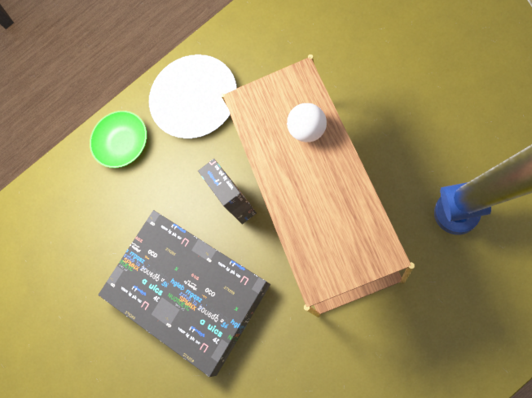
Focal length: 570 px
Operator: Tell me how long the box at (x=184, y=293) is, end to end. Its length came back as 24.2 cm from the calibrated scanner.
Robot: 24.2 cm.
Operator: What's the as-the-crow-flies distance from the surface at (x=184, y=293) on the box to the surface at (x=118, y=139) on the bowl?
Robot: 34.4 cm.
